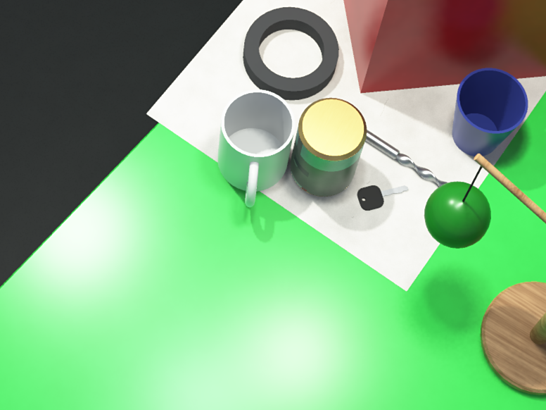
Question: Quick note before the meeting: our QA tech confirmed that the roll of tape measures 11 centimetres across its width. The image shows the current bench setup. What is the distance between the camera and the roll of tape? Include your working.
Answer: Real size = 11.0 cm (as stated)
Endpoints: (244, 41), (335, 64)
Size in pixels = sqrt((335 - 244)^2 + (64 - 41)^2) = 94 px
Focal length: about 1410 px
Distance from the camera = focal length * real size / size in pixels = 1410 * 11.0 / 94 = 165.0 cm
